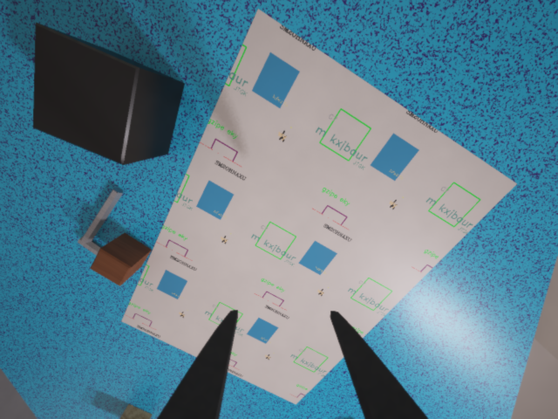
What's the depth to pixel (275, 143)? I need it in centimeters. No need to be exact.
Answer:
Maybe 17 cm.
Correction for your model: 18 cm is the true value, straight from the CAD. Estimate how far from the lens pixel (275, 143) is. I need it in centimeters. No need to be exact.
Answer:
18 cm, going by the figure you gave.
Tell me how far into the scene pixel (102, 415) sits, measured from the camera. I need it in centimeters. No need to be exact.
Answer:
The depth is 32 cm.
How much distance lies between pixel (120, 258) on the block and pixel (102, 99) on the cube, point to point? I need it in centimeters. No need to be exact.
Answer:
It comes to 12 cm.
